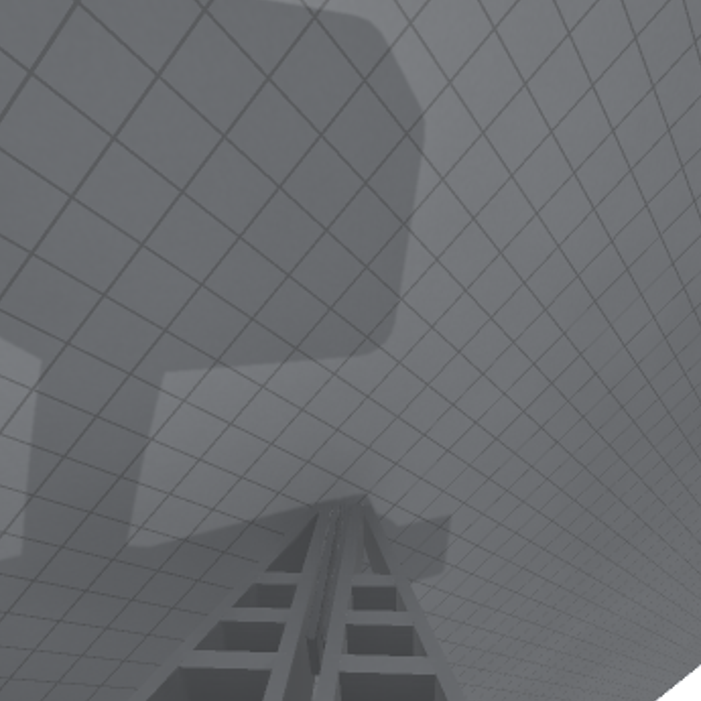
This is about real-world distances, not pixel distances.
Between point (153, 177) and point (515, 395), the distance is 0.075 m.
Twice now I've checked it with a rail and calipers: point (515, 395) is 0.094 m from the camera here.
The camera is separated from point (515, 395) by 0.094 m.
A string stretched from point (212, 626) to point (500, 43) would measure 0.088 m.
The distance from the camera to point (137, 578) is 0.086 m.
